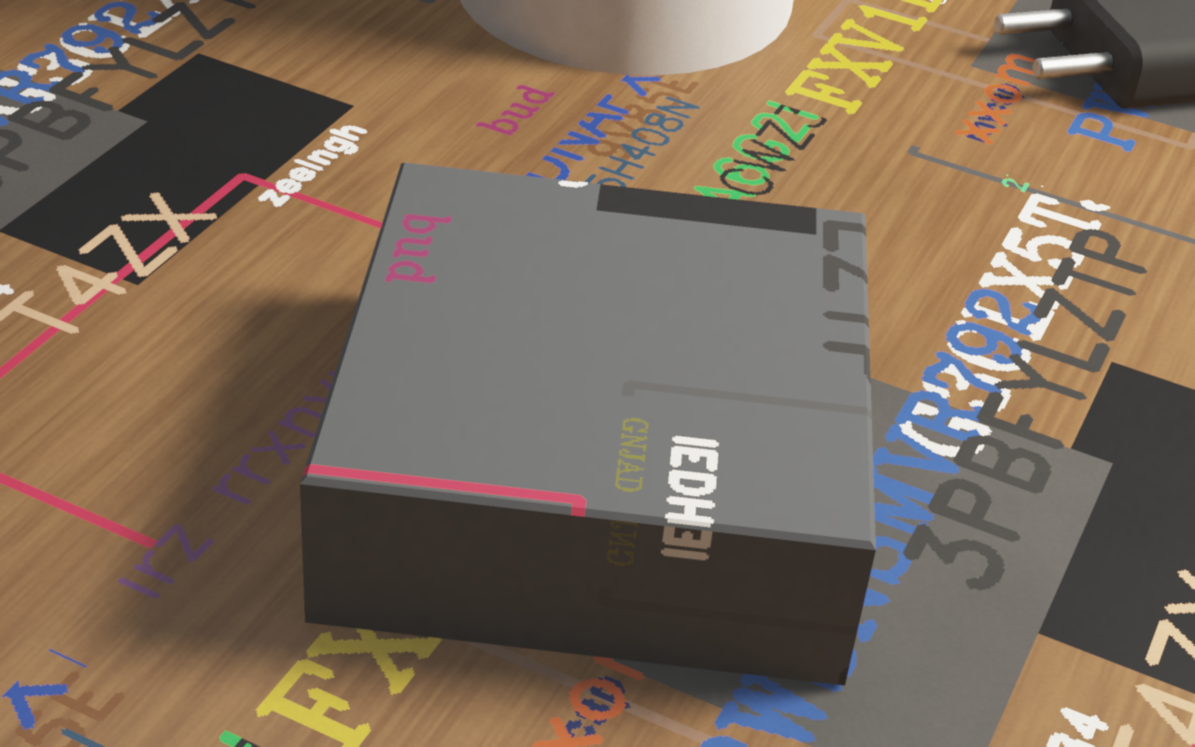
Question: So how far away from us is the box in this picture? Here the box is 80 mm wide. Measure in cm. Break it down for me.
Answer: Actual span ≈ 8.0 cm (from the question)
Edges: (330, 388), (872, 451)
Span in the image = √((872 − 330)² + (451 − 388)²) = 546 px
Focal length ≈ 1920 px
Distance from the camera = focal length × actual span ÷ span in the image = 1920 × 8.0 ÷ 546 = 28.1 cm
